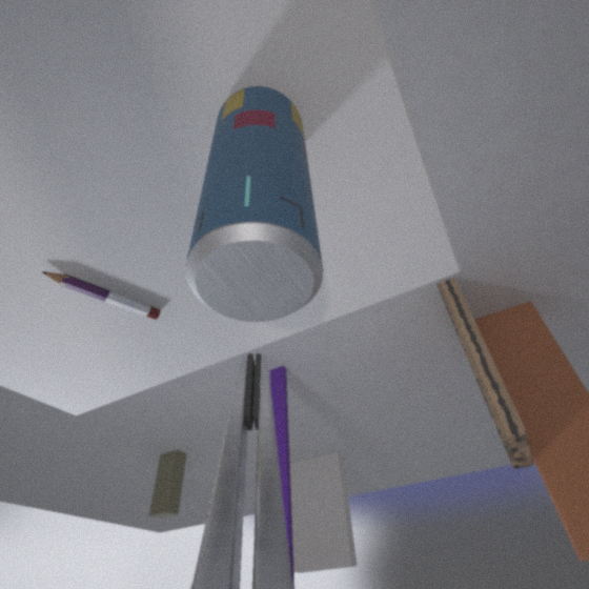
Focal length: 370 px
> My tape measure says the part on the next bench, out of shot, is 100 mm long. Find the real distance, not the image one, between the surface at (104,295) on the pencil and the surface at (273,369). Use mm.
I get 1861 mm.
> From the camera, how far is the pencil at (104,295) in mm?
Estimated at 324 mm.
